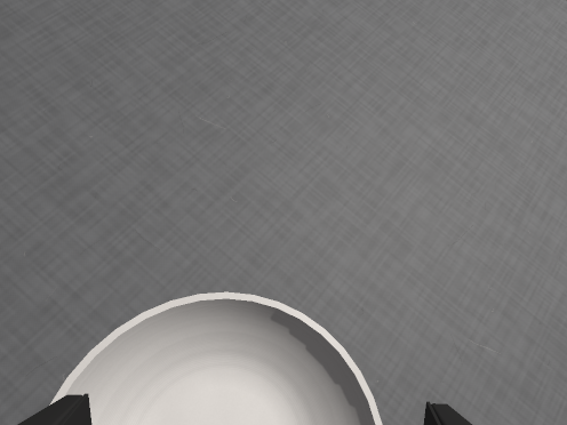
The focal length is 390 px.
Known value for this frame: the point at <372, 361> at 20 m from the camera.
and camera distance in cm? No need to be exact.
About 20 centimetres, going by the photo. Is 20 m a typo?
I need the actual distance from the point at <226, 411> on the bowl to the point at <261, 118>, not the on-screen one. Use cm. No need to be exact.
17 centimetres
